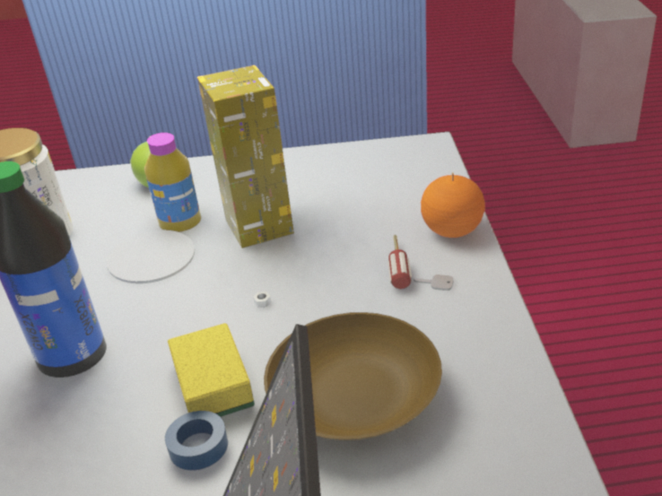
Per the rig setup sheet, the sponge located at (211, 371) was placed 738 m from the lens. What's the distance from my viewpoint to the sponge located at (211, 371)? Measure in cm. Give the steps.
738 m can't be right, so I'll go by the picture.
Physical size ≈ 5.8 cm
Endpoints: (179, 382), (242, 363)
Size in pixels = sqrt((242 - 179)^2 + (382 - 363)^2) = 66 px
Focal length ≈ 800 px
Distance = focal length * physical size / size in pixels = 800 * 5.8 / 66 = 70.3 cm
